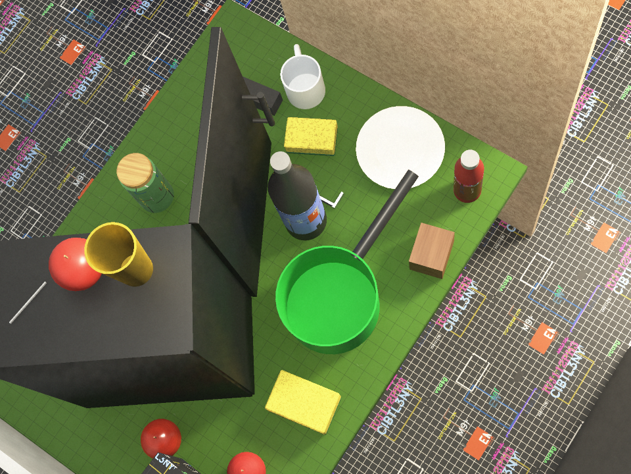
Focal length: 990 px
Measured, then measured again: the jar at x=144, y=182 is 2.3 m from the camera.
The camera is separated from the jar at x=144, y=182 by 2.3 m.
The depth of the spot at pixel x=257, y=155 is 2.32 m.
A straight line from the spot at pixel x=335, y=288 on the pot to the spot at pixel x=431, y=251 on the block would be 0.25 m long.
